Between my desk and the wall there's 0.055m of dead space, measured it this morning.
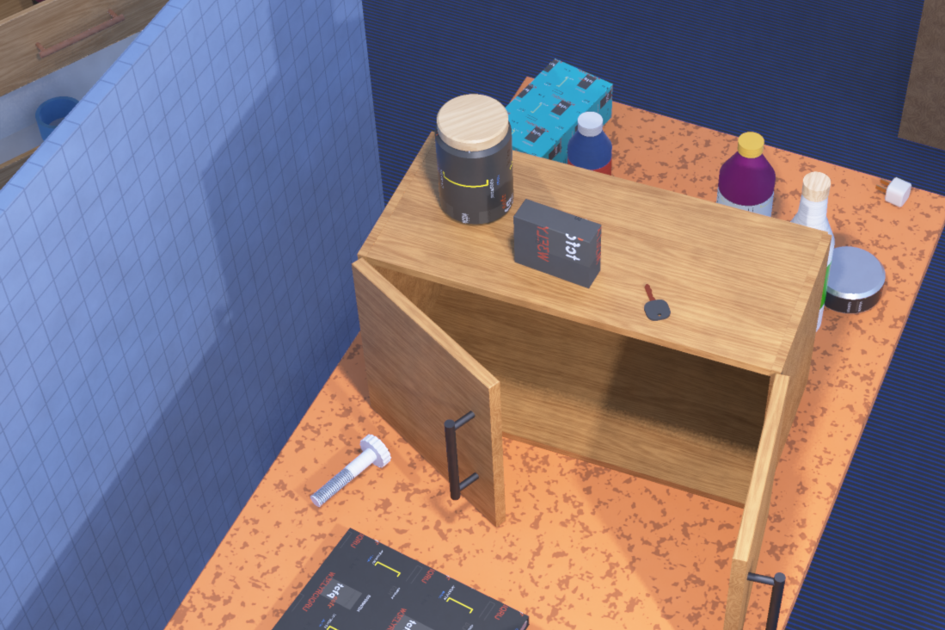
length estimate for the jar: 0.14m
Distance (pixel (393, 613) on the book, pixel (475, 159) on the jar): 0.48m
